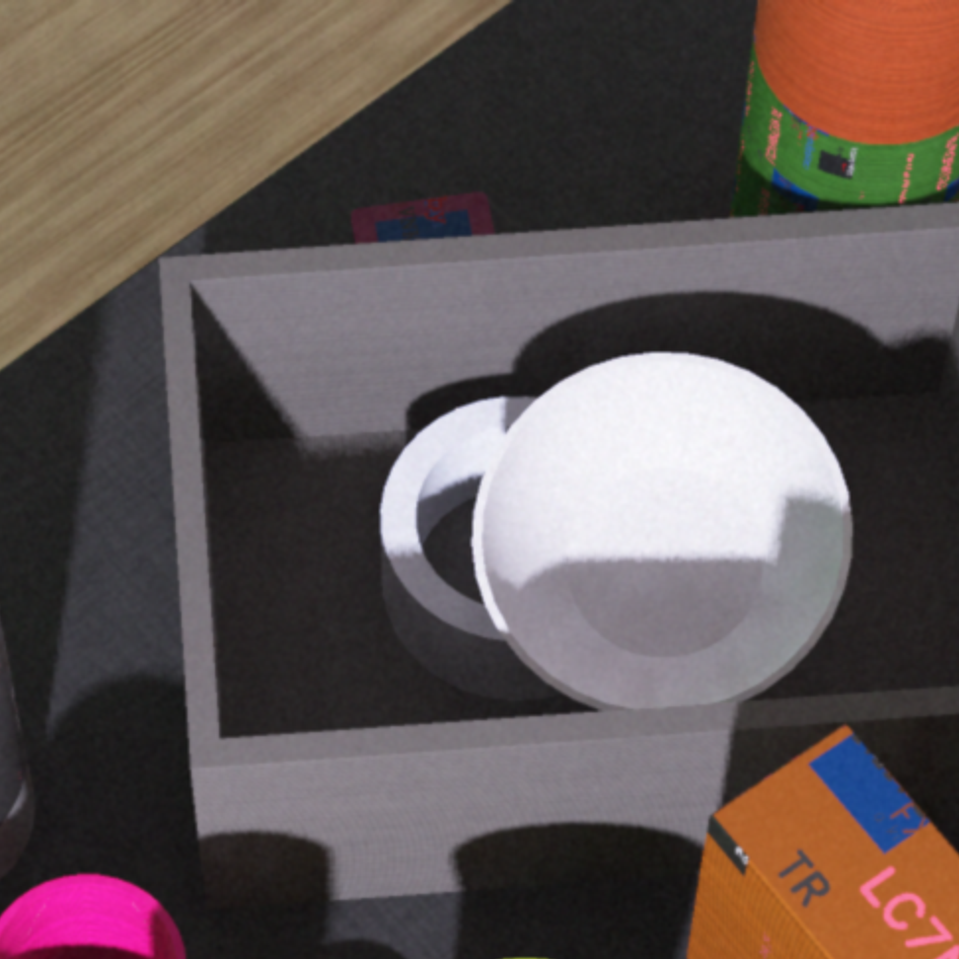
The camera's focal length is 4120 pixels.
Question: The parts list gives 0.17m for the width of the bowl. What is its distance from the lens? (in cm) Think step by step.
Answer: True size ≈ 17.0 cm (from the question)
Edges: (473, 543), (849, 516)
Size in pixels = √((849 - 473)² + (543 - 516)²) = 377 px
Depth = focal length × true size / size in pixels = 4120 × 17.0 / 377 = 185.8 cm
